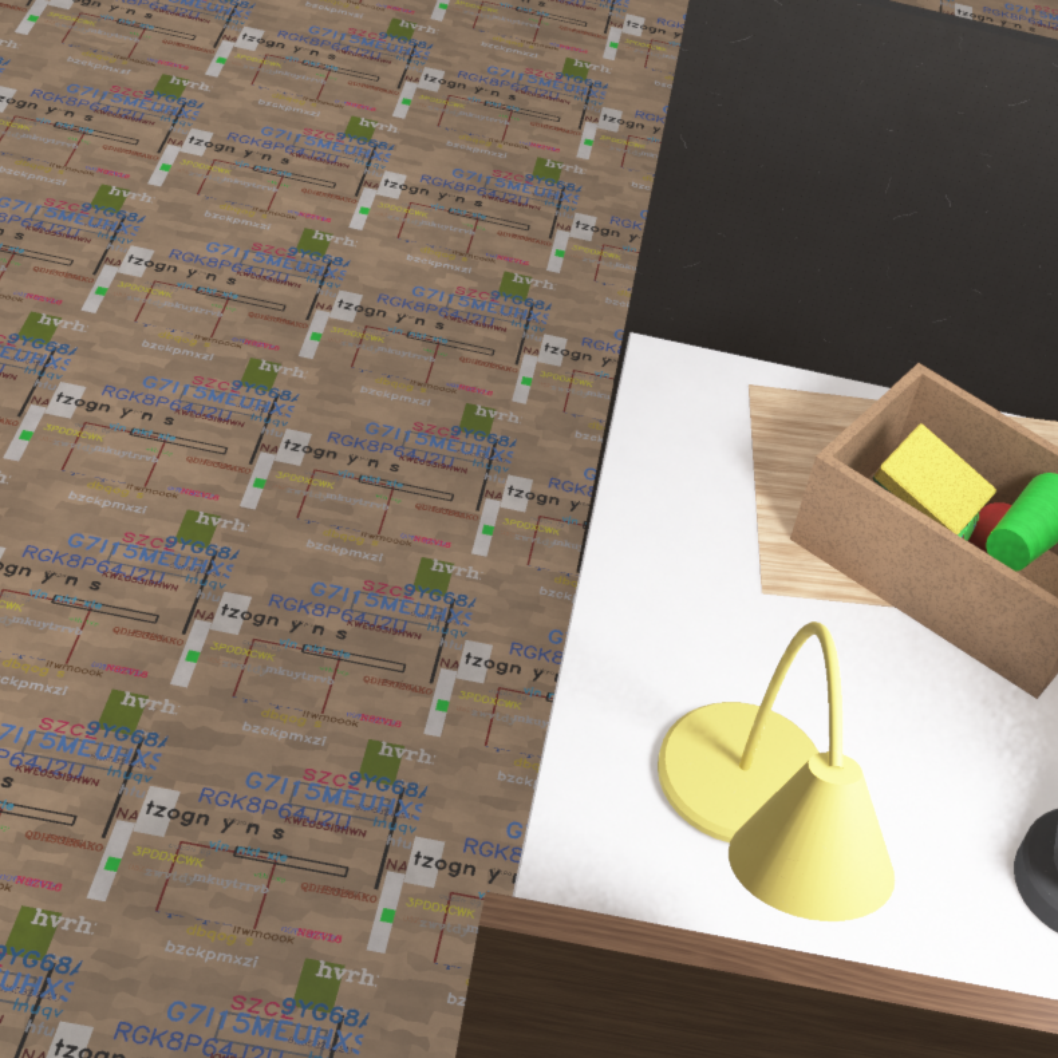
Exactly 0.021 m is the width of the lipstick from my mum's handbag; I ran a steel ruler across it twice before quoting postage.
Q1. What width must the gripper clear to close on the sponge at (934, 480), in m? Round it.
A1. 0.1 m

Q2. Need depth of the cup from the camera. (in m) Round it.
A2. 1.8 m

